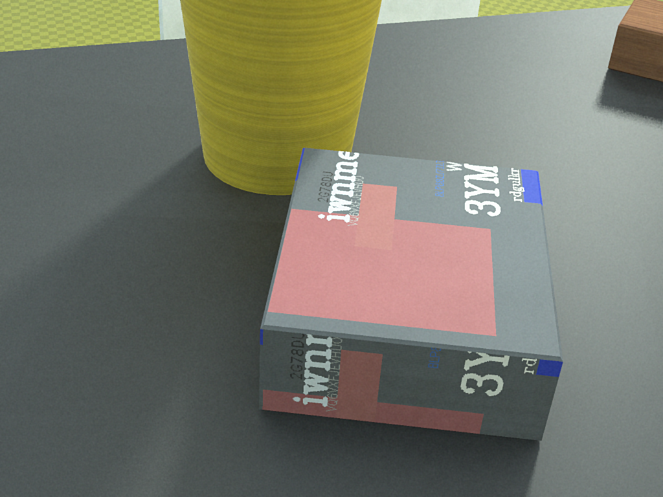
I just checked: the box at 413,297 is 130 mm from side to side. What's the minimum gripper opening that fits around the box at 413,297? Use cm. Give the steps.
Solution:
Physical size = 13.0 cm (your figure)
No estimate is needed, so the answer is 13.0 cm.
